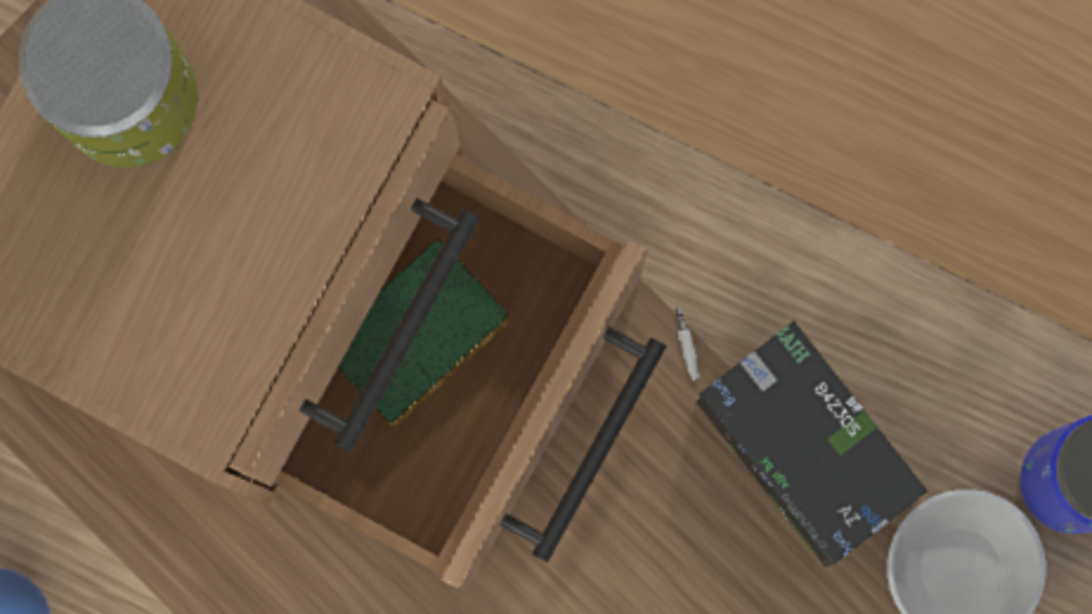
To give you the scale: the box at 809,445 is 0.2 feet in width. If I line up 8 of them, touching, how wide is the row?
Going by the figure you gave, it's 1.6 feet.
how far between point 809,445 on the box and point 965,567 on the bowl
Straight-line distance, point 809,445 on the box to point 965,567 on the bowl: 0.4 feet.
